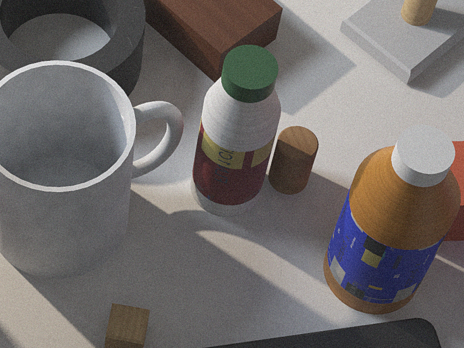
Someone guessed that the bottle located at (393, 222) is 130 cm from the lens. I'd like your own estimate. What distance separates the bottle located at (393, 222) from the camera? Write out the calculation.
Physical size ≈ 5.7 cm
Opposite edges: (347, 194), (442, 242)
Apparent size = √((442 - 347)² + (242 - 194)²) = 106 px
Focal length ≈ 1280 px
Depth = focal length × physical size / apparent size = 1280 × 5.7 / 106 = 68.8 cm
